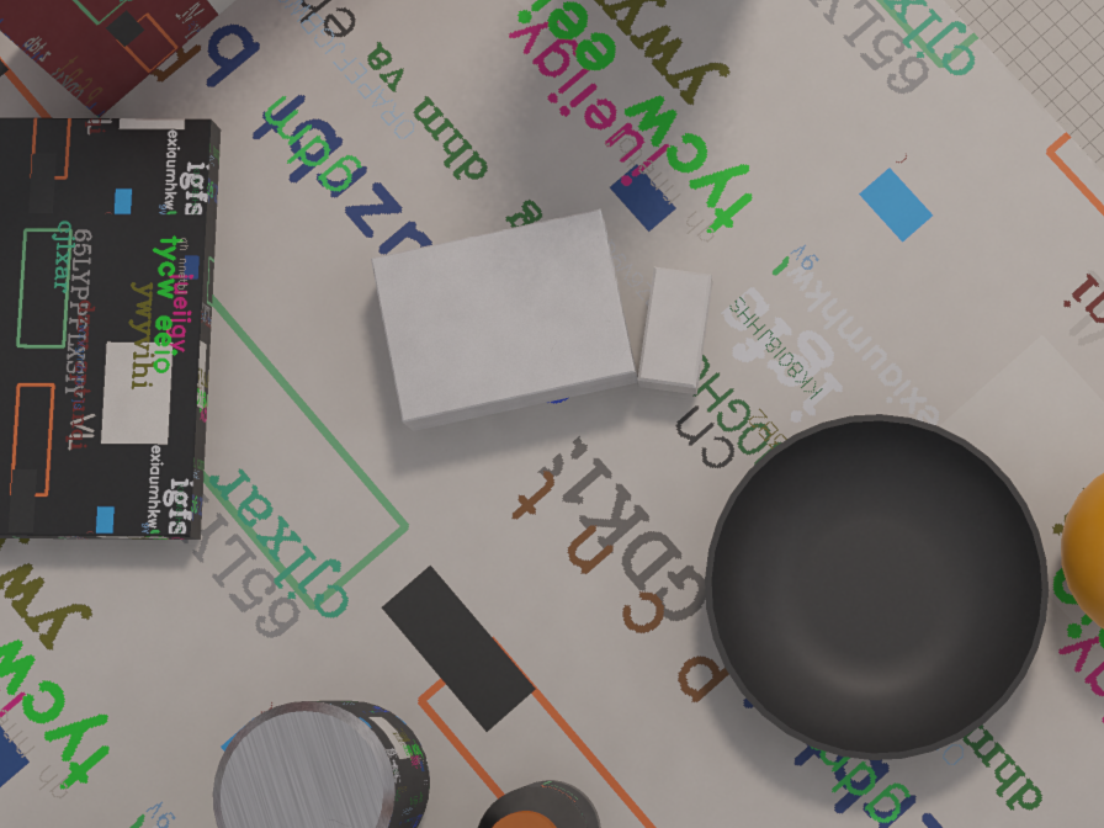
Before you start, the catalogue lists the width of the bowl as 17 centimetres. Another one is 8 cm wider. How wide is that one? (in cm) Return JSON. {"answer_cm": 25}
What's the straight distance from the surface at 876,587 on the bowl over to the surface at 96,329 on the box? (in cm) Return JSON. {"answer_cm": 42}
